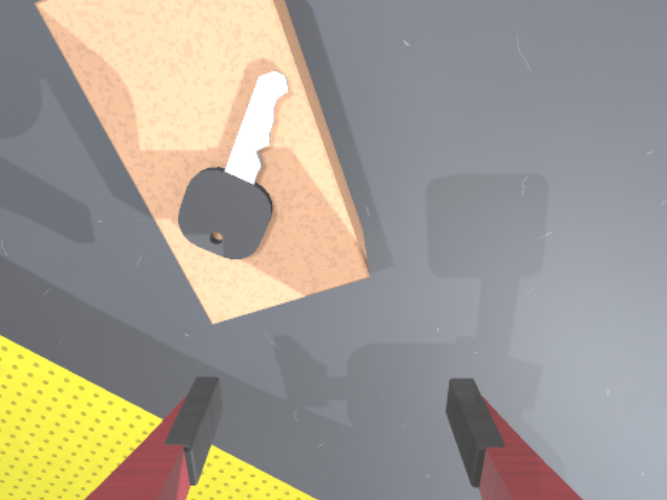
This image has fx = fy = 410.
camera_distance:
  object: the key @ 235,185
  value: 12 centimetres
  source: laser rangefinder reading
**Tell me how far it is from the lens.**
The camera is 12 centimetres from the key @ 235,185.

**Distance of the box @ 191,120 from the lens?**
The depth is 11.6 centimetres.

